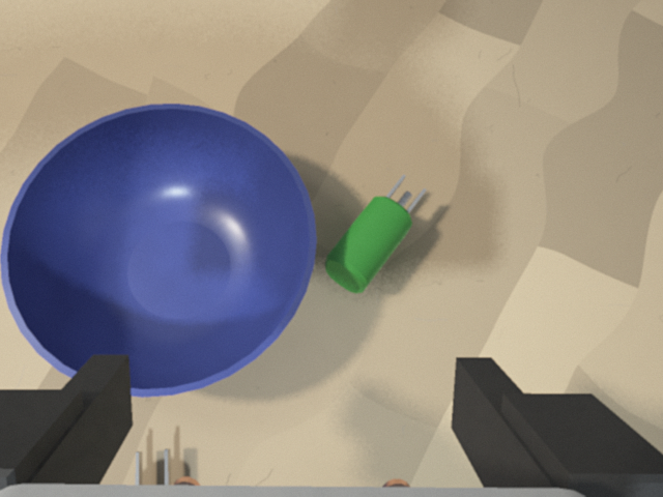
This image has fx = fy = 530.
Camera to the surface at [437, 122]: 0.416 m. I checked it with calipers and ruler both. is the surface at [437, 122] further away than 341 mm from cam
yes
